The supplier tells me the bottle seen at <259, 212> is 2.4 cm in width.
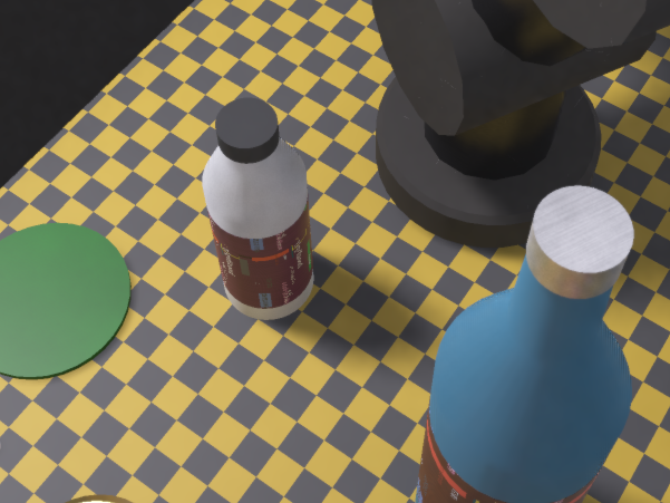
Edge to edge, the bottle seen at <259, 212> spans 2.4 cm.
